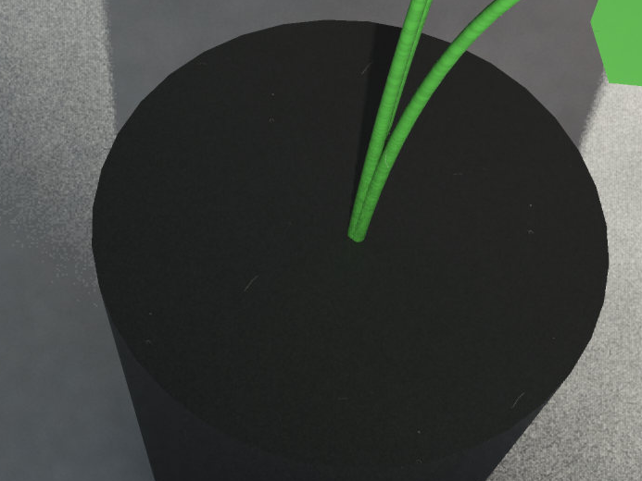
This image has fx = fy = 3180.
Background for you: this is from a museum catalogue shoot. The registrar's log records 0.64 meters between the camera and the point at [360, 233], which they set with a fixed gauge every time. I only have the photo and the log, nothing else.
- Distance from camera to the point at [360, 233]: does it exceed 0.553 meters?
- yes
